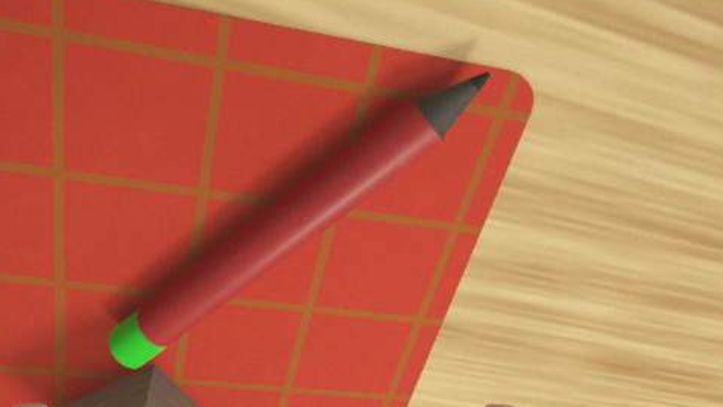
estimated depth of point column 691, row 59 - 17 cm
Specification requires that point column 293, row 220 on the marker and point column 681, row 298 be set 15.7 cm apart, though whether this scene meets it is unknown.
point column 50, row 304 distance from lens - 18.1 cm
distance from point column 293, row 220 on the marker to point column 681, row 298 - 15.3 cm
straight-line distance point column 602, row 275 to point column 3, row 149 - 19.7 cm
